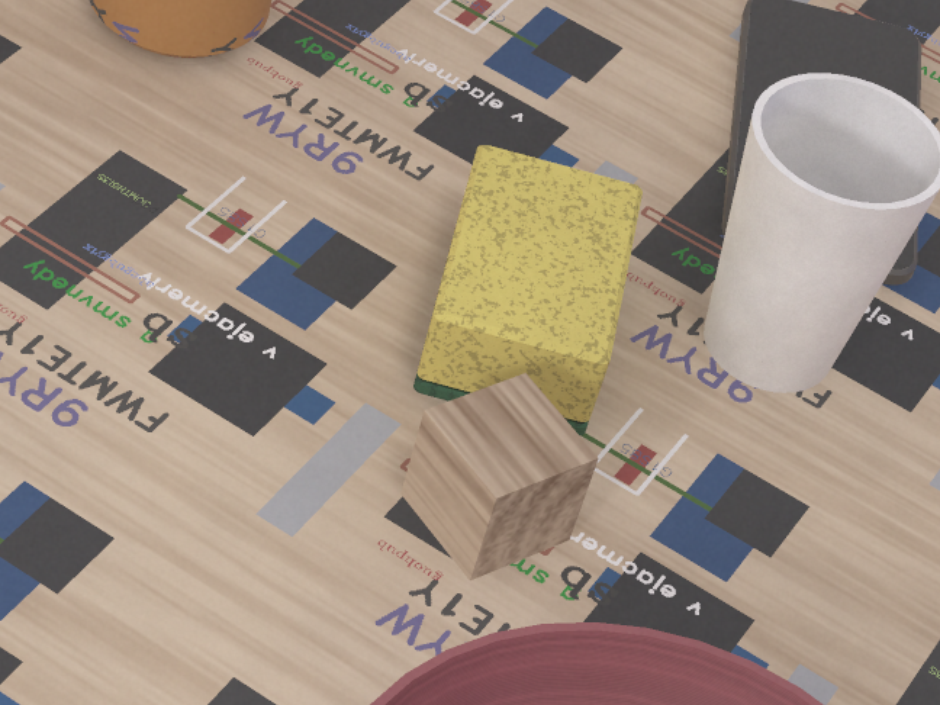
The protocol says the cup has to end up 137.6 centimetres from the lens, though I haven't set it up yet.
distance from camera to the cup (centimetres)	92.3
